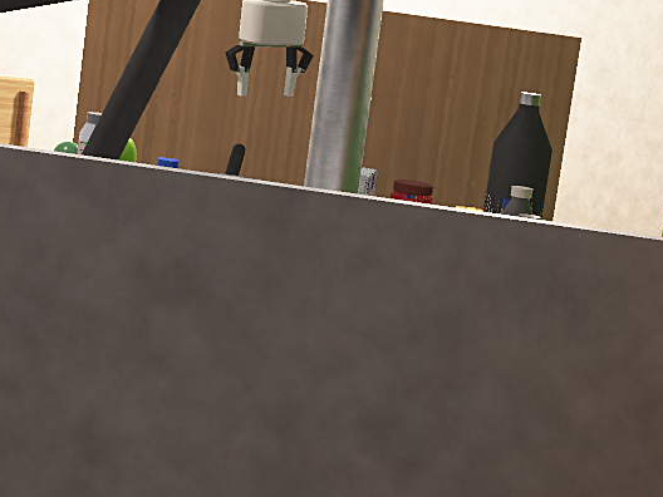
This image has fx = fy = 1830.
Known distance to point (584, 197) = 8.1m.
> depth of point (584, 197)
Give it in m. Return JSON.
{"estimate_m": 8.1}
